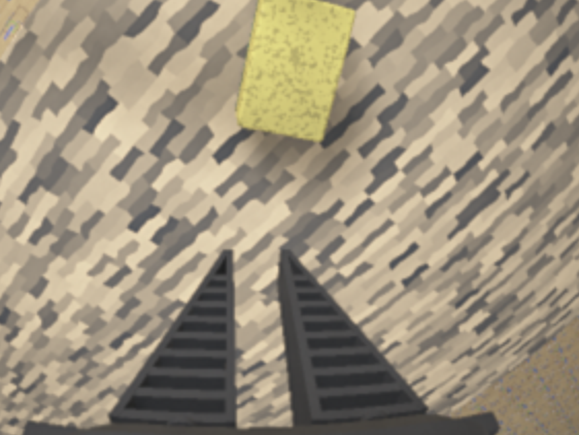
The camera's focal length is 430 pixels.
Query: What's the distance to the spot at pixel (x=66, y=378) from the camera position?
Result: Its depth is about 431 millimetres.
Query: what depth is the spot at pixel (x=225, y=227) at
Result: I'd say 356 millimetres.
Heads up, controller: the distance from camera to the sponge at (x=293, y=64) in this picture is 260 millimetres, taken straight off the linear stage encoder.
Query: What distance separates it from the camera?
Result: Depth: 260 millimetres.
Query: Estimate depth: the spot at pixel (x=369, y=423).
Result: The depth is 68 millimetres.
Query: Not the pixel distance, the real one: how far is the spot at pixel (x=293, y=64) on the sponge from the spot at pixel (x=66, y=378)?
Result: Straight line: 421 millimetres.
